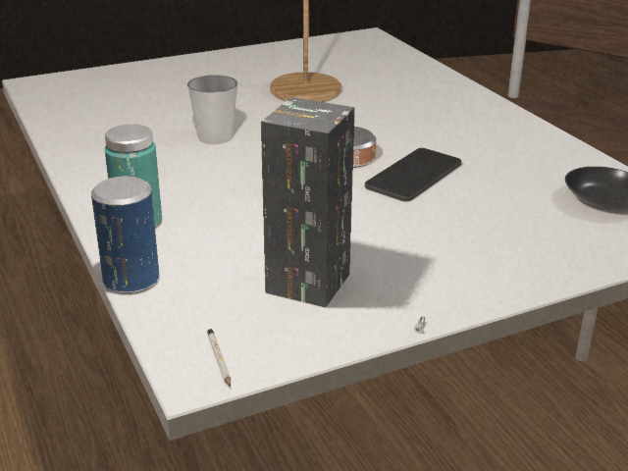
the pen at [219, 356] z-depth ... 903 mm
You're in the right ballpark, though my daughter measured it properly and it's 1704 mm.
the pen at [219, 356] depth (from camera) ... 1704 mm
